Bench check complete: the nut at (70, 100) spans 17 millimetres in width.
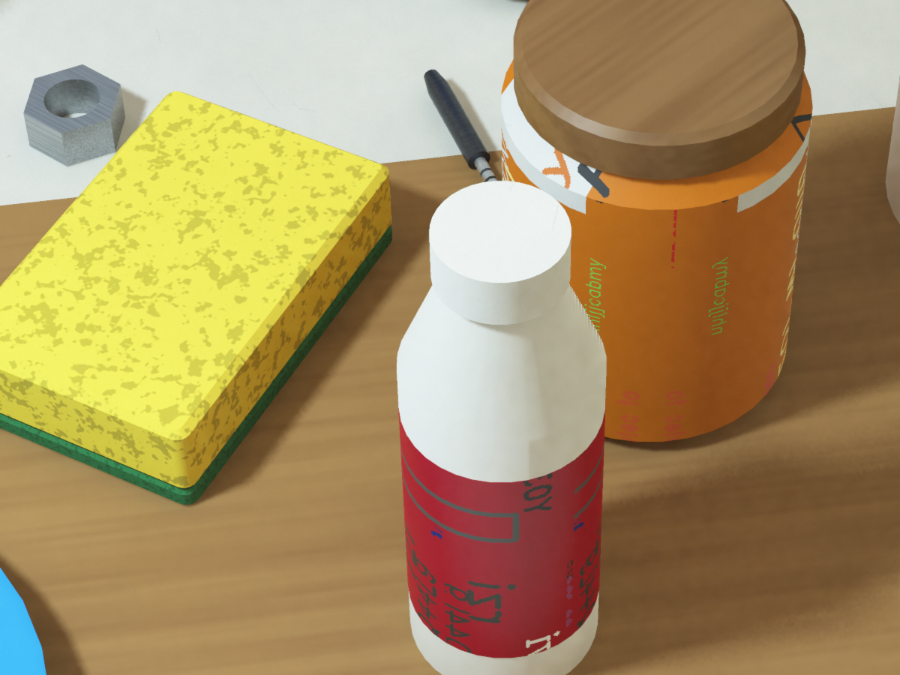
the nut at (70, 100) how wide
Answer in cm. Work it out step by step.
Actual size = 1.7 cm (given)
There's nothing to calculate: the width is 1.7 cm.
